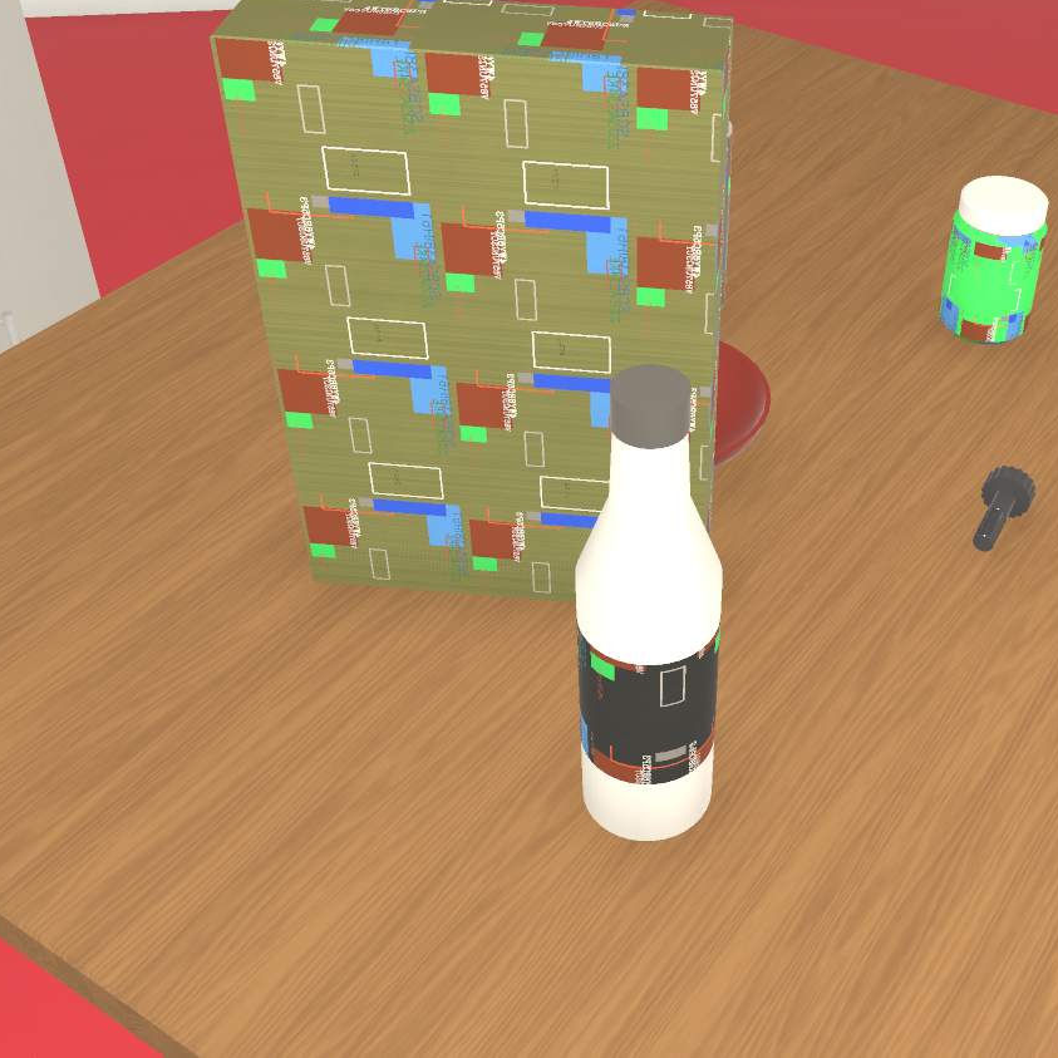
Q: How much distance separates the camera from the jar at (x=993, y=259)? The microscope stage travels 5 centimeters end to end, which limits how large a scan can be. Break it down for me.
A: Actual size ≈ 5.8 cm
Edge pixels: (949, 251), (1039, 269)
Size in the image = sqrt((1039 - 949)^2 + (269 - 251)^2) = 92 px
Focal length ≈ 1500 px
Depth = focal length * actual size / size in the image = 1500 * 5.8 / 92 = 94.6 cm
